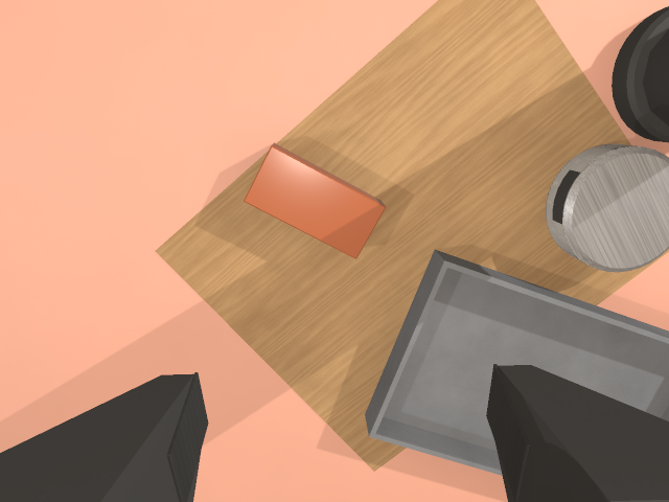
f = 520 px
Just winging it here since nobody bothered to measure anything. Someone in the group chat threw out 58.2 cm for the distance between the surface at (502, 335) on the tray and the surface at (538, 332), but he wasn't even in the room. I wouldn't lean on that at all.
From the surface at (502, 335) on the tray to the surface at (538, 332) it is 2.8 cm.
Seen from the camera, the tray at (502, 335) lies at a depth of 39.8 cm.
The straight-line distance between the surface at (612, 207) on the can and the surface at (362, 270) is 17.2 cm.
